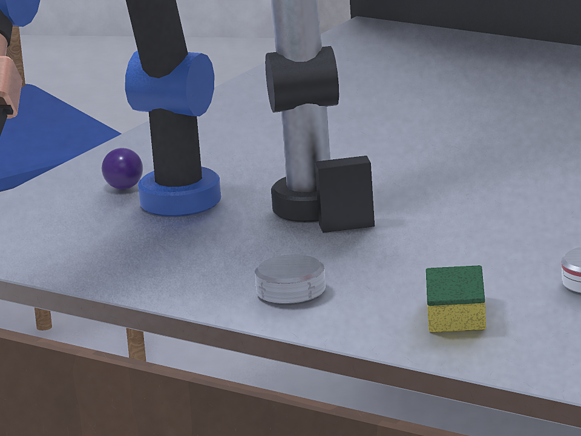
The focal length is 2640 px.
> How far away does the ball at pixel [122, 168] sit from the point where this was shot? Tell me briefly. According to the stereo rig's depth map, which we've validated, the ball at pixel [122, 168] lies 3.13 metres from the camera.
Using the given value, 3.13 metres.
